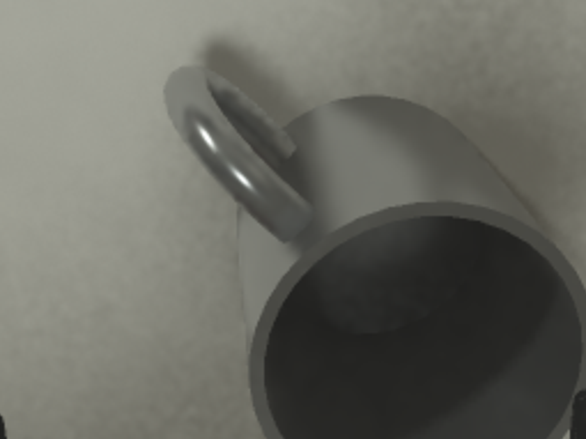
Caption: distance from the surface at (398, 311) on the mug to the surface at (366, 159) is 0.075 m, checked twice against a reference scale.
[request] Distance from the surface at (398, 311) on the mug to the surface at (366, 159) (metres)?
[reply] 0.075 m
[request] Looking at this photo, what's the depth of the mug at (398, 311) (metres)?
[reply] 0.277 m
